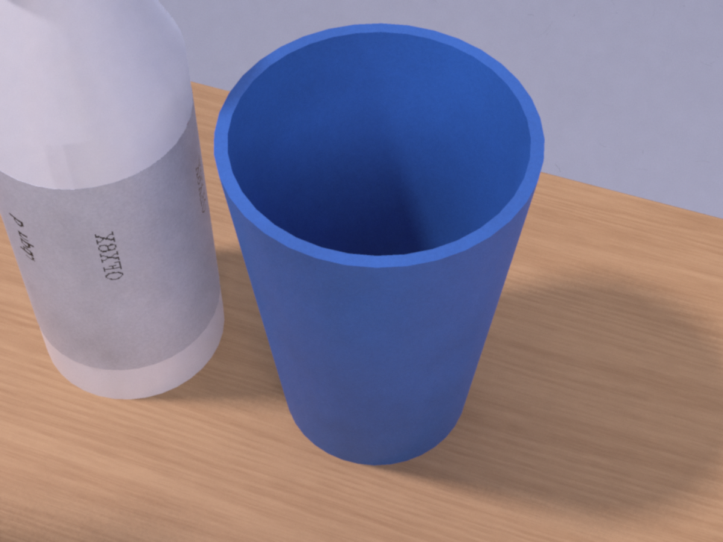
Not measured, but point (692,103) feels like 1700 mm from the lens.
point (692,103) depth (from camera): 1343 mm
